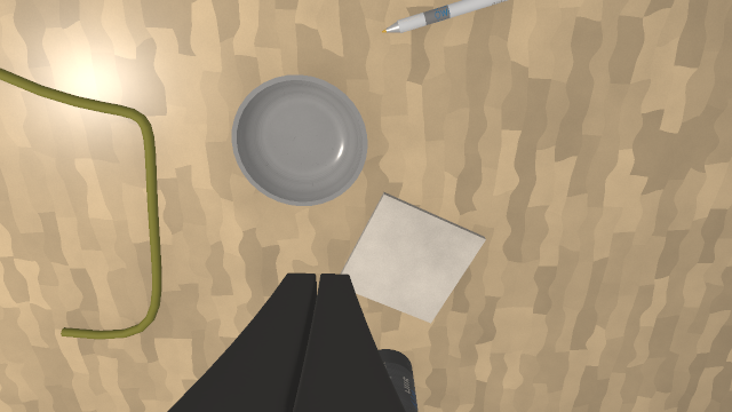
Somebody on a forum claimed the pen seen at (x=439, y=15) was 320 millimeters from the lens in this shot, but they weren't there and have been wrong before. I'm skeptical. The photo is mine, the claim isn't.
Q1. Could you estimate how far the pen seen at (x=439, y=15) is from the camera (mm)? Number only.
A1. 265

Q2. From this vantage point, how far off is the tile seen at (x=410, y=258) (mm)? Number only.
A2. 333

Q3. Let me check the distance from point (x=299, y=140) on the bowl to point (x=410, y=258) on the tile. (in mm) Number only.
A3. 113

